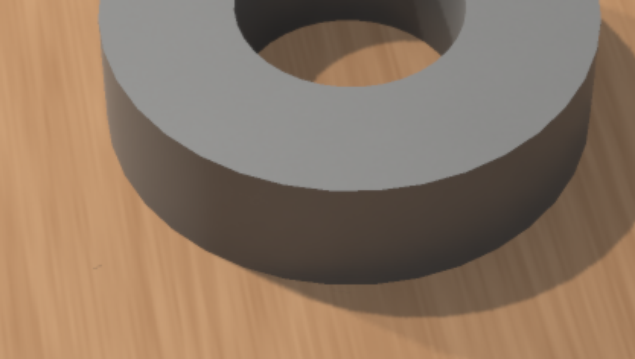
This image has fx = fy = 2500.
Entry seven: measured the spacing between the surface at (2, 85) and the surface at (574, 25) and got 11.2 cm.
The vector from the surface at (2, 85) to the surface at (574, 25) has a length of 11.2 cm.
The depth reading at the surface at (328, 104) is 44.8 cm.
